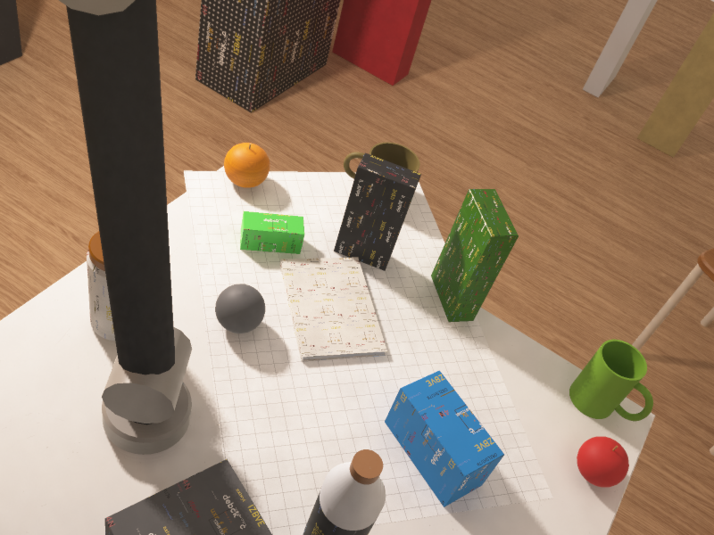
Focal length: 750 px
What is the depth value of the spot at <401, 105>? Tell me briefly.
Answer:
3119 millimetres, roughly.
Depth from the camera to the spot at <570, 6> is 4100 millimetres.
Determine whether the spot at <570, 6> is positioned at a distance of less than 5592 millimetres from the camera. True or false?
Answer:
True
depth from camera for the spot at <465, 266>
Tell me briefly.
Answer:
It's 1049 millimetres away.
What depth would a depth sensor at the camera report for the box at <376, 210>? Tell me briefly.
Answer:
The camera is 1073 millimetres from the box at <376, 210>.
